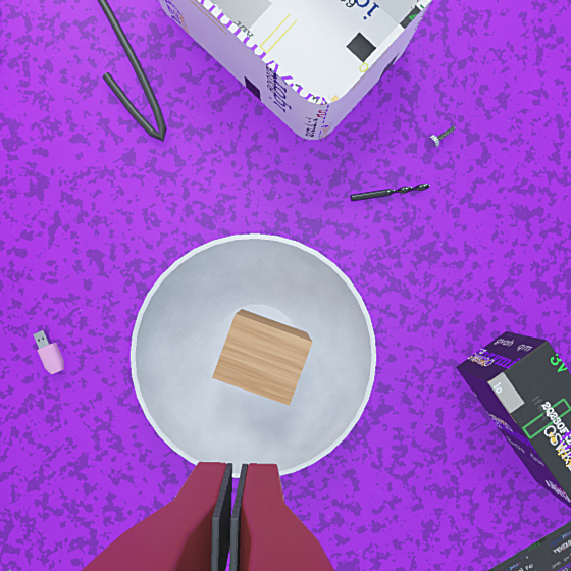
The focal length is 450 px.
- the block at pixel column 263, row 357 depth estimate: 291mm
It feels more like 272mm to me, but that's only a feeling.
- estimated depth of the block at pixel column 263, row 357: 291mm
